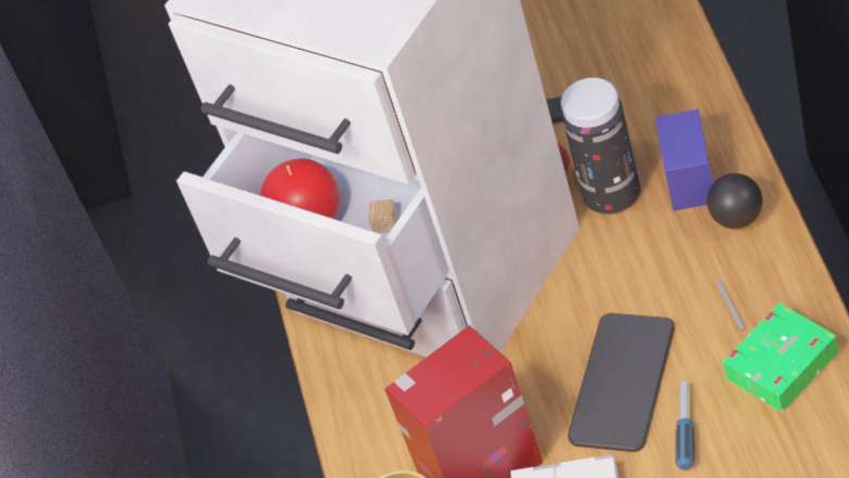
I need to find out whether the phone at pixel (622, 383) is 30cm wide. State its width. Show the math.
Distance ~ 224.8 cm
Edge pixels: (585, 372), (657, 391)
Span in the image = sqrt((657 - 585)**2 + (391 - 372)**2) = 74 px
Focal length ~ 2320 px
Actual span = distance * span in the image / focal length = 224.8 * 74 / 2320 = 7.2 cm
